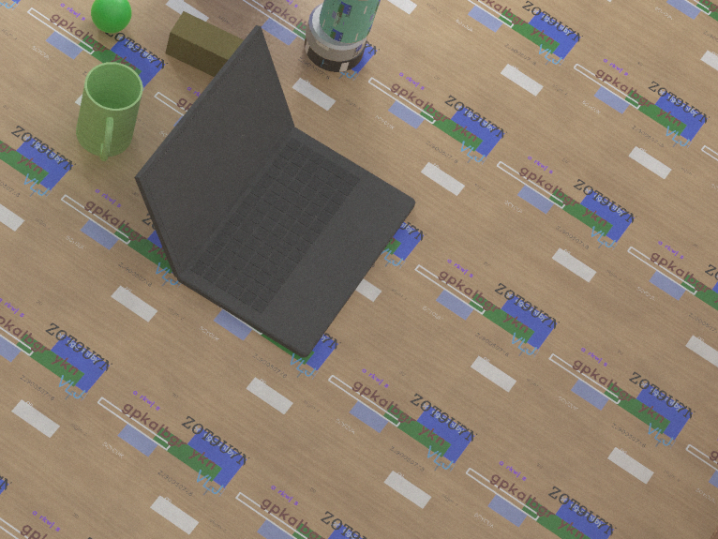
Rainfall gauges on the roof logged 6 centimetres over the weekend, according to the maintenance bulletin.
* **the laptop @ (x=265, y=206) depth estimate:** 368 centimetres
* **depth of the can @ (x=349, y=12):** 371 centimetres
